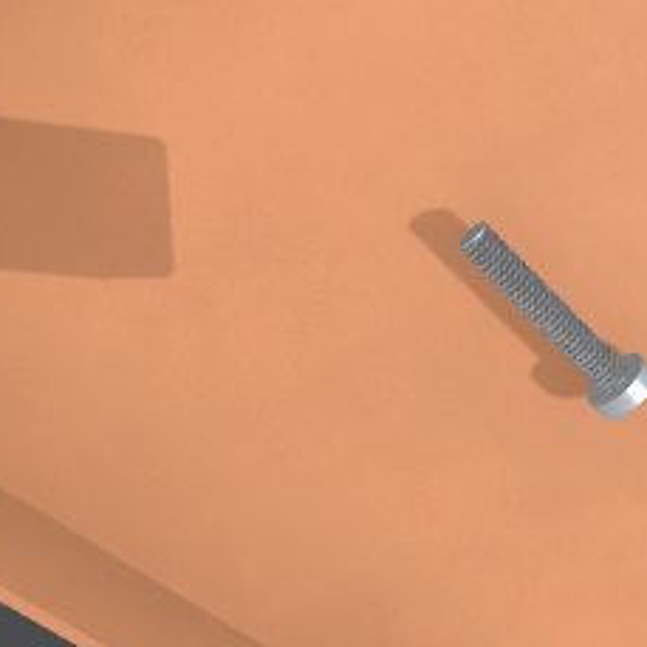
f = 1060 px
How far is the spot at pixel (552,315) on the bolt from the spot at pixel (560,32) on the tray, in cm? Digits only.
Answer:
4.3
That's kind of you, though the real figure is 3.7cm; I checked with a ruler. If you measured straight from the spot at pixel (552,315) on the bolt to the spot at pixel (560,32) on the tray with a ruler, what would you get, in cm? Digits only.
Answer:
3.7
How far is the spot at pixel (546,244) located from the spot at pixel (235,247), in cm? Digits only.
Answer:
4.3
